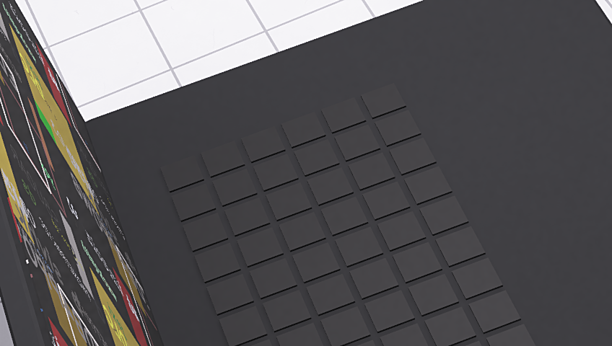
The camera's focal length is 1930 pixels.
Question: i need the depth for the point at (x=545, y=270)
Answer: 77.8 centimetres

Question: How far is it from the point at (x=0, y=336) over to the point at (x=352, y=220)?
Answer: 15.8 centimetres

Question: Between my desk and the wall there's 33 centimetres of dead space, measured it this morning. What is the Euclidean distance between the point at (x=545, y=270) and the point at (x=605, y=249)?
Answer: 2.6 centimetres

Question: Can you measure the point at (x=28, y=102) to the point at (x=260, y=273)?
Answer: 14.2 centimetres

